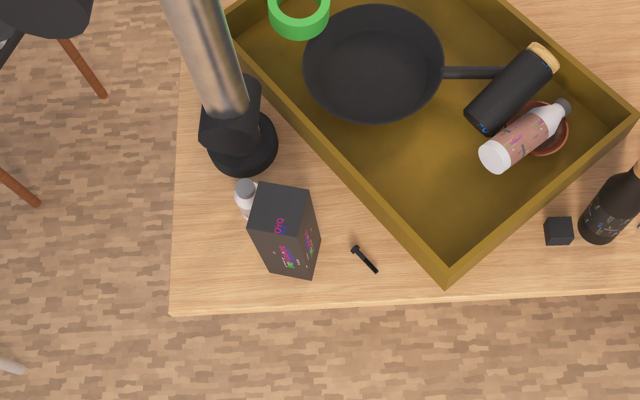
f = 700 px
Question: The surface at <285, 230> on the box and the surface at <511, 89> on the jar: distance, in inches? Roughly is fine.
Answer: 17 inches.

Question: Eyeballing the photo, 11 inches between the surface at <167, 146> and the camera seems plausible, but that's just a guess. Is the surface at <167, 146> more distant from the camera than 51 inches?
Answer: Yep.

